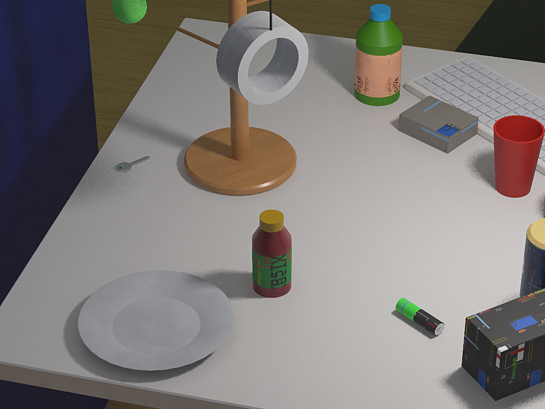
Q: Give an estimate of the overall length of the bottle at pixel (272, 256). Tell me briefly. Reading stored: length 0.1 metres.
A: Using the given value, 0.1 metres.
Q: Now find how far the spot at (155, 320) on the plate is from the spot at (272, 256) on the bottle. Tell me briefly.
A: 0.14 metres
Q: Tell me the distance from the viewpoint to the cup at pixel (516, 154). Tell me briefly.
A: Depth: 1.8 metres.
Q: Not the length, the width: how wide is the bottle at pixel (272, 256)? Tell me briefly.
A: 0.04 metres wide.
